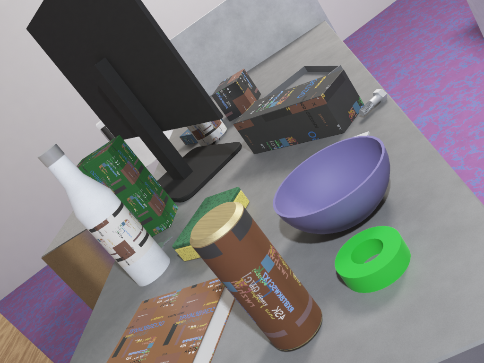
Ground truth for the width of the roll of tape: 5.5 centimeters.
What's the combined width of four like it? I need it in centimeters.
22 centimeters.
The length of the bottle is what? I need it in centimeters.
20.5 centimeters.
